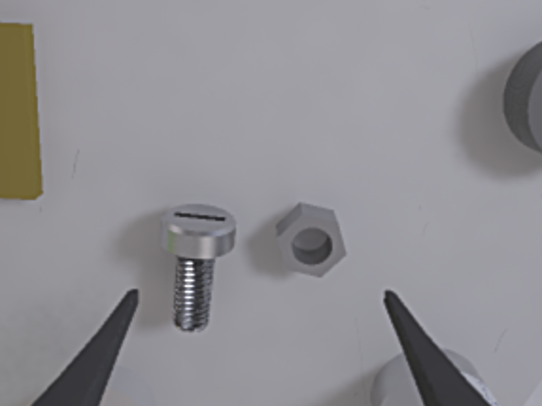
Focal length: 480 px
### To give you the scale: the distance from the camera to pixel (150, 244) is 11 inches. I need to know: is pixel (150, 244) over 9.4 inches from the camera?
yes

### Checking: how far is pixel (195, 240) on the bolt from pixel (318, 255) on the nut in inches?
2.9

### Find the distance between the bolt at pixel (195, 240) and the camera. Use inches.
9.3

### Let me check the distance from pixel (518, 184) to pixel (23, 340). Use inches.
11.9

